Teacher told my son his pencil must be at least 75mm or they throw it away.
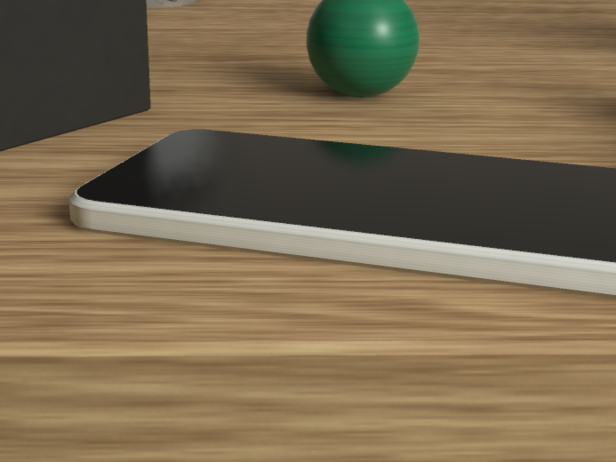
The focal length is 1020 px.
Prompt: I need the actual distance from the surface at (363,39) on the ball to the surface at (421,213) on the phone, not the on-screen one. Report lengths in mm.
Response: Close to 140mm.

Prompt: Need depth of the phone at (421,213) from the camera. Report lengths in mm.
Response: Estimated at 239mm.

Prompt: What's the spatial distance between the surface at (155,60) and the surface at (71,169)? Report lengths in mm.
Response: Just about 165mm.

